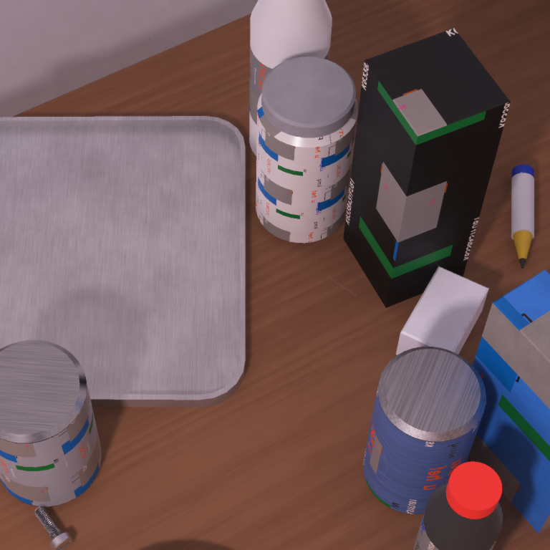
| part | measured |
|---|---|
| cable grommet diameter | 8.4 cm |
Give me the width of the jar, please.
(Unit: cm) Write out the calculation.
Depth ≈ 90.9 cm
Endpoints: (257, 148), (352, 150)
Span in pixels = √((352 - 257)² + (150 - 148)²) = 95 px
Focal length ≈ 1260 px
True span = depth · span in pixels / focal length = 90.9 · 95 / 1260 = 6.9 cm
